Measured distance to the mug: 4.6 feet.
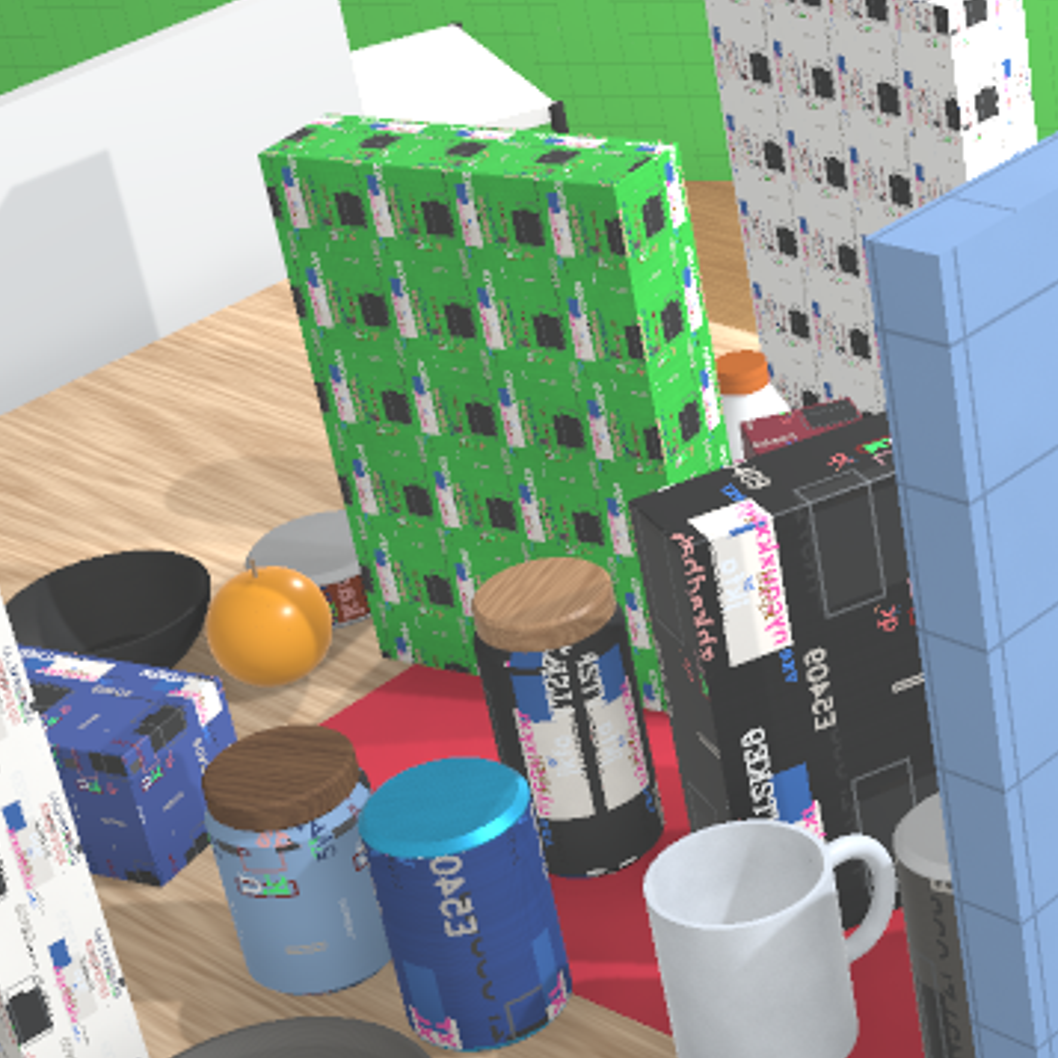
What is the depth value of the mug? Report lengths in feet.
4.6

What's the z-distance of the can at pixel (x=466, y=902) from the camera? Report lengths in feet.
4.7

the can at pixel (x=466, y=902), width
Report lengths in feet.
0.3

